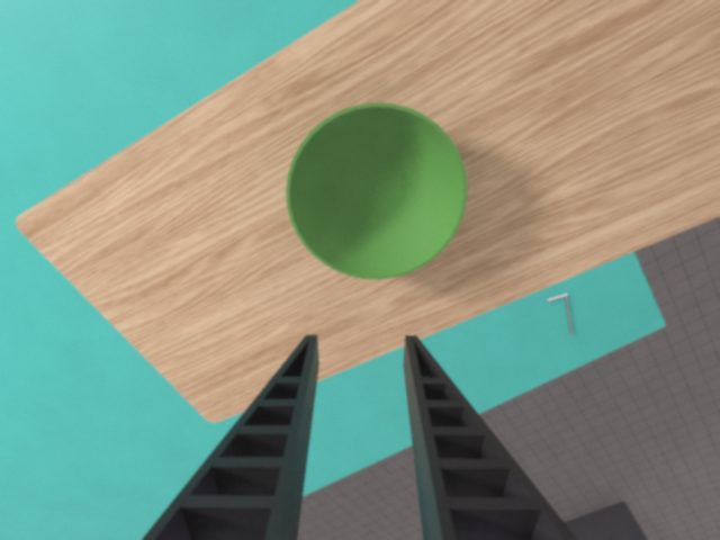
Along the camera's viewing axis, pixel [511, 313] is 18 in out.
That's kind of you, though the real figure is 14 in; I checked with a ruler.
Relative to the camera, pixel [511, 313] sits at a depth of 14 in.
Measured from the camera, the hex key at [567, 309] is 14 in away.
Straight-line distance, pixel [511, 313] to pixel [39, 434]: 20 in.
